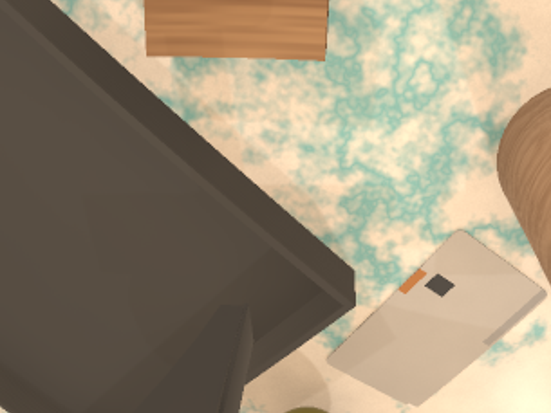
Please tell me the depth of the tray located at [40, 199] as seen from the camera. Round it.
~21 centimetres
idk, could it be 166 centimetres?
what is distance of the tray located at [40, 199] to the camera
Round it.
~21 centimetres
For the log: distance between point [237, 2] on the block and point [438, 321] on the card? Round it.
~15 centimetres
